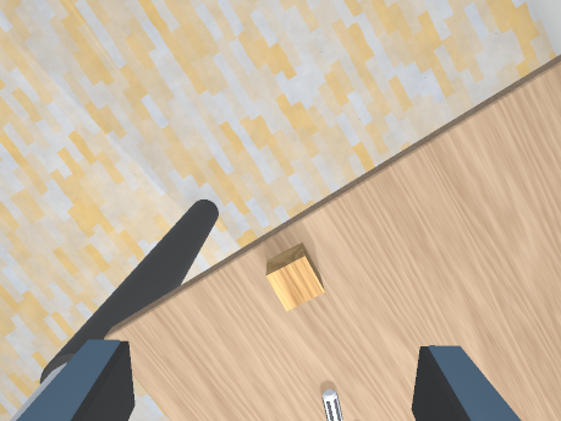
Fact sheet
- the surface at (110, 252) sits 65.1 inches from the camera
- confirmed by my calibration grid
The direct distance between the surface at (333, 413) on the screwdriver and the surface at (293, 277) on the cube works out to 9.5 inches.
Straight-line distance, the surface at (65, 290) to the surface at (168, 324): 52.6 inches.
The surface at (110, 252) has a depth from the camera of 65.1 inches.
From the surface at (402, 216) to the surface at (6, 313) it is 71.5 inches.
